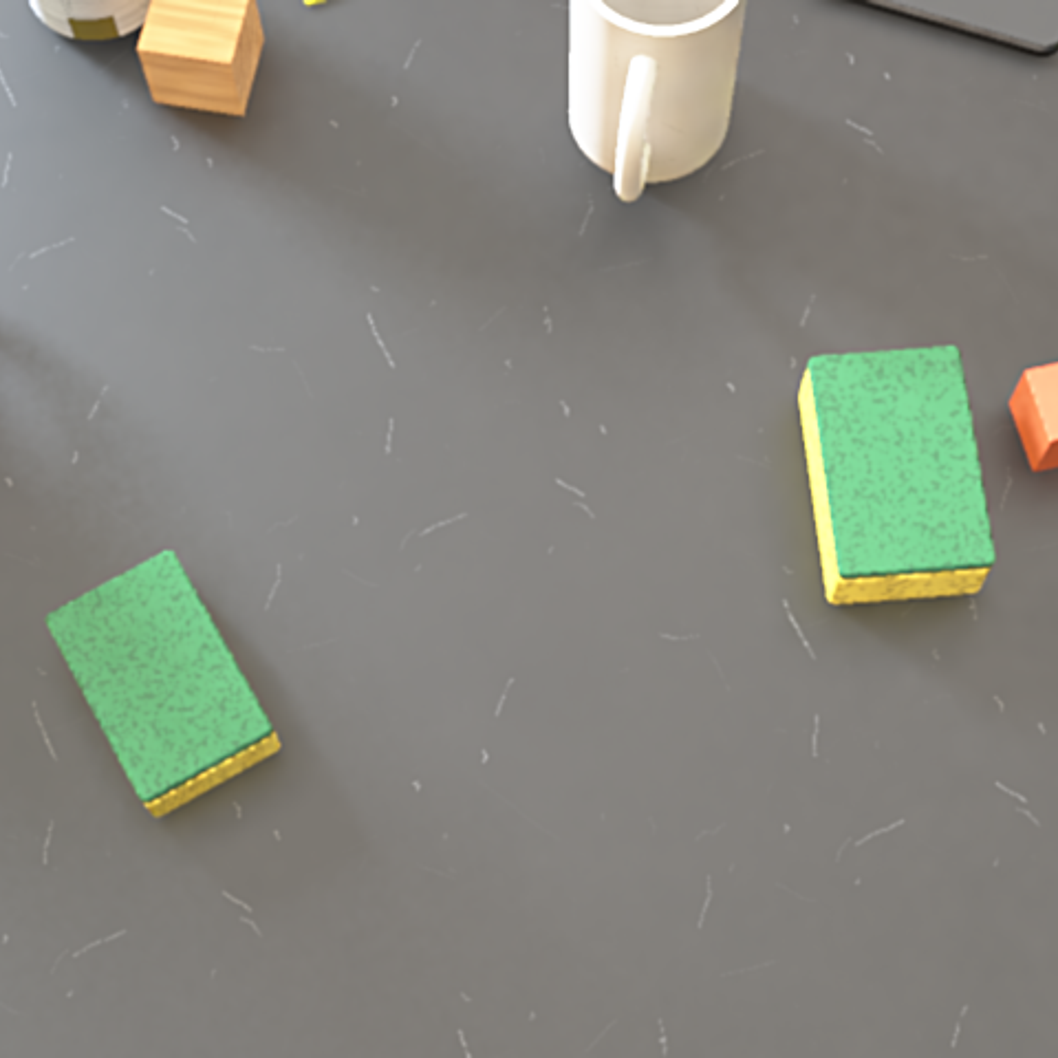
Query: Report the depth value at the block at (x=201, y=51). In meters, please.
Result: 0.898 metres
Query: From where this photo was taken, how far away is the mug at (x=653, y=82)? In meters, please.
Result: 0.83 metres
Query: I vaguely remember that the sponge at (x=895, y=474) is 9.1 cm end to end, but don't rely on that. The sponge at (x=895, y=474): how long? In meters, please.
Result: 0.098 metres
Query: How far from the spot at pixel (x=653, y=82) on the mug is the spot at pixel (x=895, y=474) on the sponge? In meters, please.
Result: 0.18 metres
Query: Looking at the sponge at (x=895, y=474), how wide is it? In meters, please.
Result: 0.064 metres
